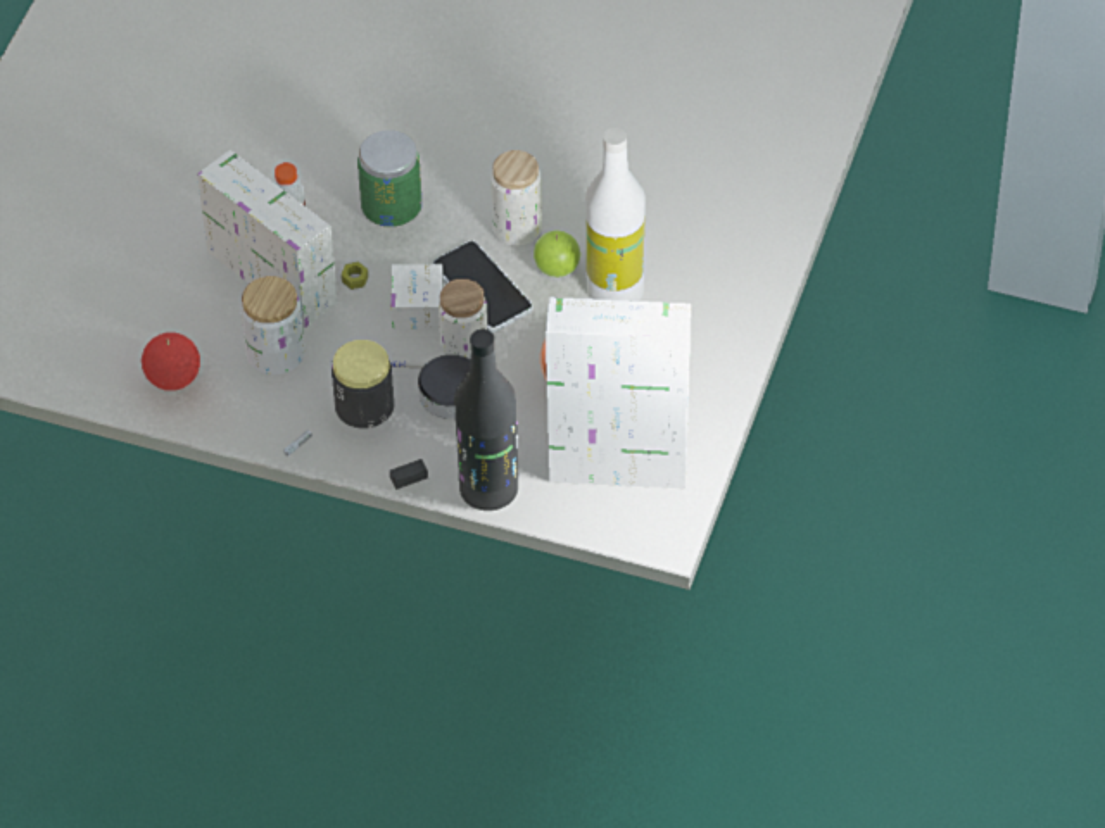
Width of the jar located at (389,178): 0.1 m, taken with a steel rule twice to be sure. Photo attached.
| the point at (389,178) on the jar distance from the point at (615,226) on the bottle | 0.43 m |
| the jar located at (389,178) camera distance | 6.26 m |
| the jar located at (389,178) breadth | 0.1 m |
